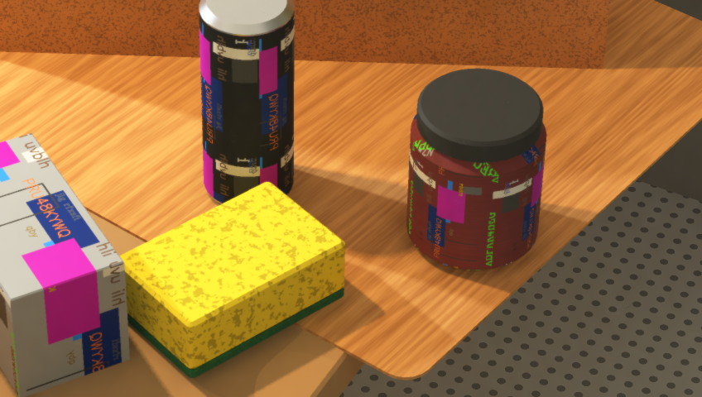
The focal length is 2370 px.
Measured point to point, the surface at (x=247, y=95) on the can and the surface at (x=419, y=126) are 0.1 m apart.
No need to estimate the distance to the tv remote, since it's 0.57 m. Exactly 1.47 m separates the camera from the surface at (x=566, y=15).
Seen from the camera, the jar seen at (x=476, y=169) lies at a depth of 1.3 m.
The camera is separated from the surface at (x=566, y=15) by 1.47 m.
